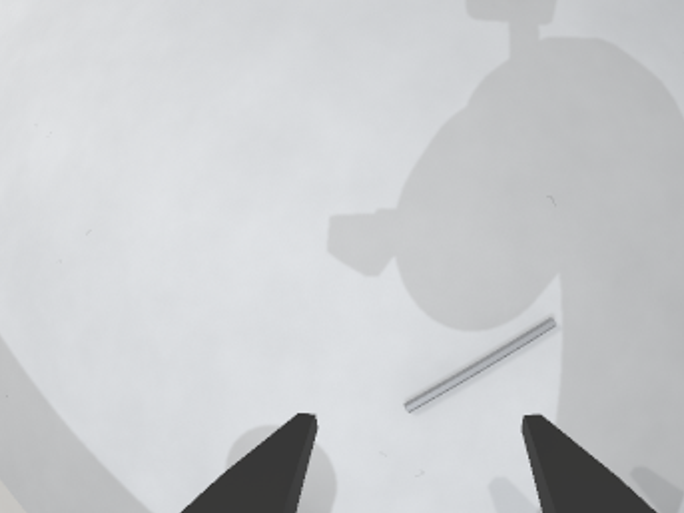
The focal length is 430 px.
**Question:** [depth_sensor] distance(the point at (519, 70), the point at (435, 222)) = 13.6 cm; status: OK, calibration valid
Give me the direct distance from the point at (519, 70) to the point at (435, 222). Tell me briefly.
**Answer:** It's 13.6 cm, as stated.

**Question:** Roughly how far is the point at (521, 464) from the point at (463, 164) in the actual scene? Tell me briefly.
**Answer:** I get 20.9 cm.

